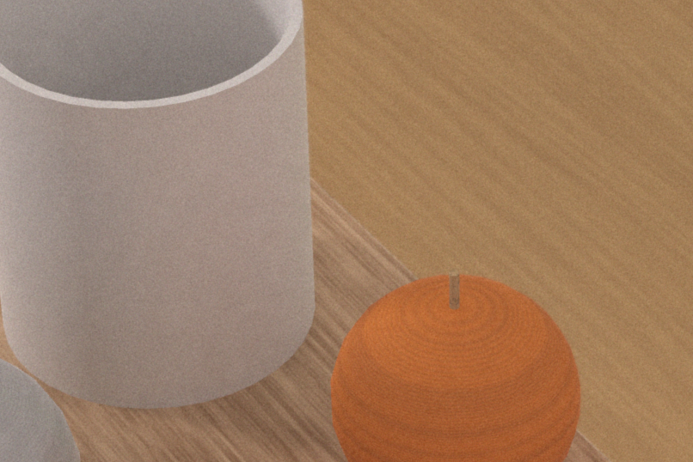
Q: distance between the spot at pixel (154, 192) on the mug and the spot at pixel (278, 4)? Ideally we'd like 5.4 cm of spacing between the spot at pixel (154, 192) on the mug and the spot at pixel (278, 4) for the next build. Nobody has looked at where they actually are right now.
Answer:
6.8 cm or so.
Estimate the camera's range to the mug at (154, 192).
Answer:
Close to 83.3 cm.
